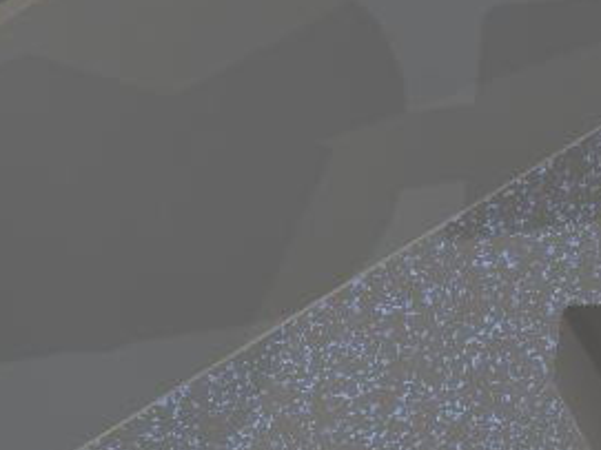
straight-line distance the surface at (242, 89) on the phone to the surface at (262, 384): 2.3 in
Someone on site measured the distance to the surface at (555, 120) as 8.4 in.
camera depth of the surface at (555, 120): 8.4 in
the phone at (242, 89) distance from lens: 7.5 in
